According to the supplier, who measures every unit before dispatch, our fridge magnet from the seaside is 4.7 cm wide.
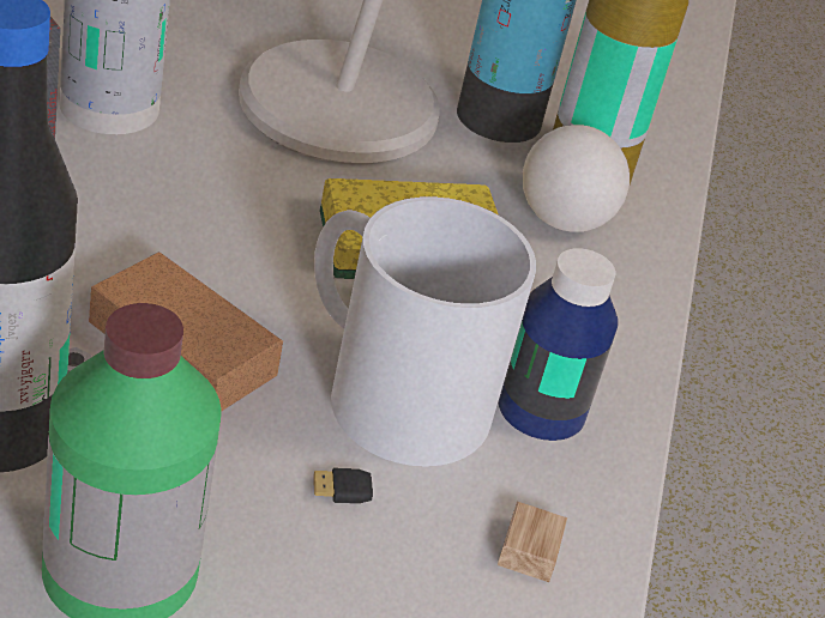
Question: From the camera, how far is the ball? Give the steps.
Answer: Real span ≈ 6.4 cm
Opposite edges: (523, 178), (628, 178)
Span in the image = 628 - 523 = 105 px
Focal length ≈ 1500 px
Depth = focal length · real span / span in the image = 1500 · 6.4 / 105 = 91.4 cm
